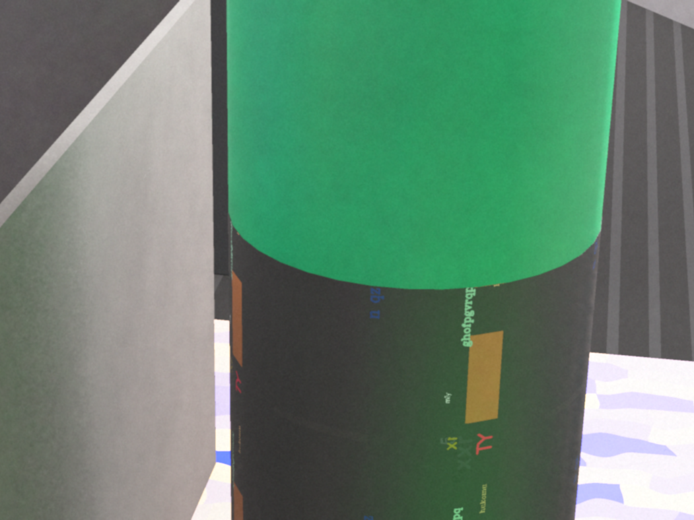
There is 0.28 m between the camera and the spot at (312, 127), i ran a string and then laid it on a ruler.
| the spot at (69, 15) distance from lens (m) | 0.411 |
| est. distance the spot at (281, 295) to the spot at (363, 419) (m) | 0.025 |
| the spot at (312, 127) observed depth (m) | 0.28 |
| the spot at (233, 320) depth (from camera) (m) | 0.316 |
